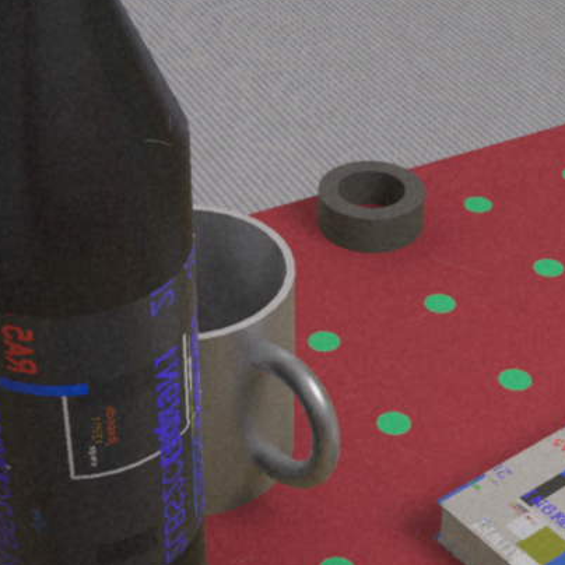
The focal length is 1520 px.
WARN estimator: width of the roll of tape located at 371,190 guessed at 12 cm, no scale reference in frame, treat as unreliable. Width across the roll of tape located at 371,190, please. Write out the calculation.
Distance ~ 70.2 cm
Endpoints: (318, 206), (423, 206)
Apparent size = 423 - 318 = 105 px
Real size = distance * apparent size / focal length = 70.2 * 105 / 1520 = 4.8 cm
